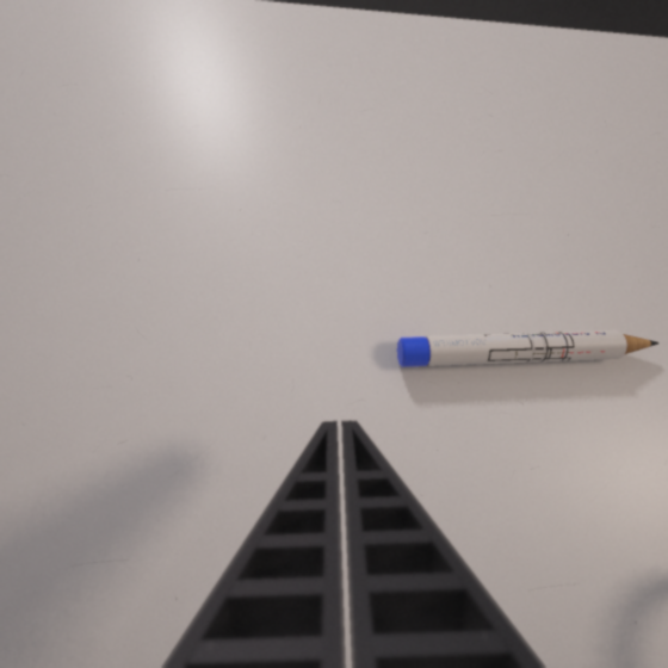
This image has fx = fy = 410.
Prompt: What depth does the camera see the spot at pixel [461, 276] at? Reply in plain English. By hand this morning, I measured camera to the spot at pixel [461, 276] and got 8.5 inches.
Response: Measured from the camera, the spot at pixel [461, 276] is 8.5 inches away.

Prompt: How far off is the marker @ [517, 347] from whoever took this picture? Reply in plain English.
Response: The depth of the marker @ [517, 347] is 7.4 inches.

